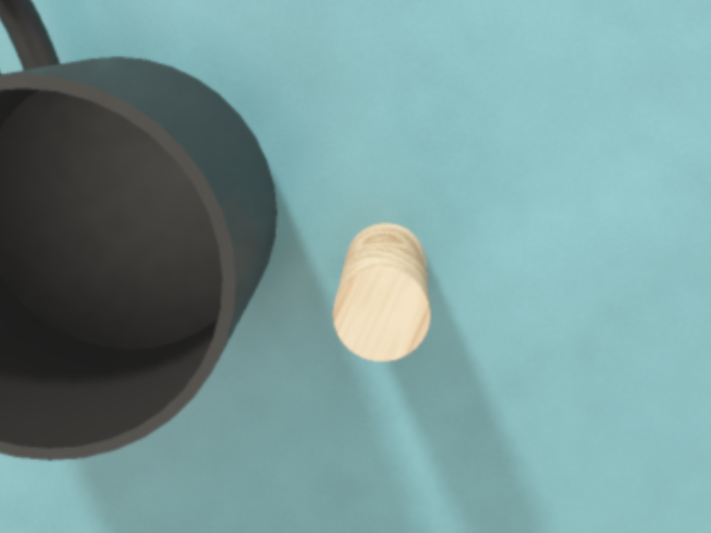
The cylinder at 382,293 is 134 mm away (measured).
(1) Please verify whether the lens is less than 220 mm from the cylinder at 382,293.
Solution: yes
